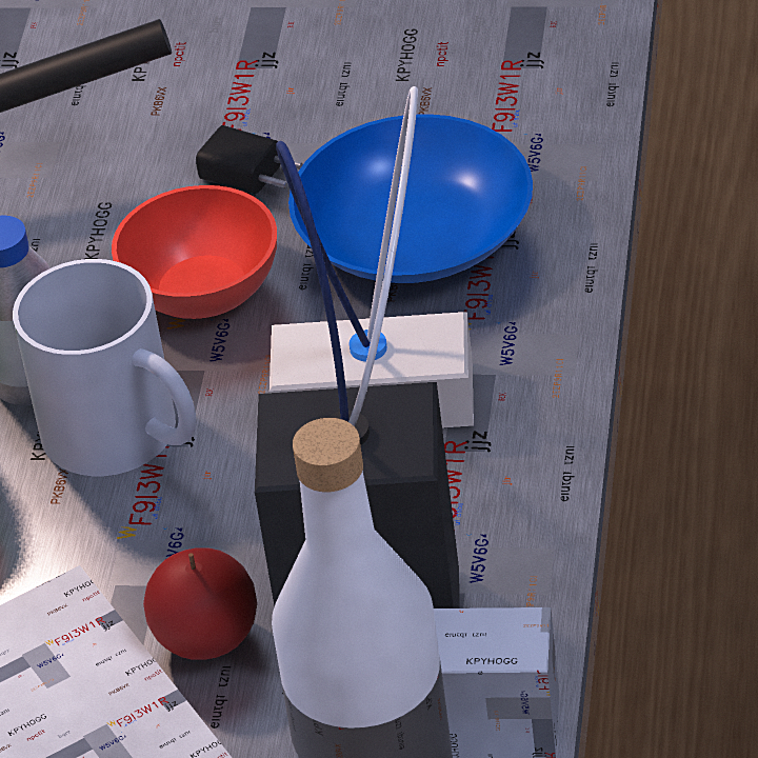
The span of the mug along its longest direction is 0.12 m.
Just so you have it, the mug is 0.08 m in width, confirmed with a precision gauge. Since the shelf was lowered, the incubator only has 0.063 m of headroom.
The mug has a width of 0.08 m.
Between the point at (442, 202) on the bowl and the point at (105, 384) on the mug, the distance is 0.29 m.
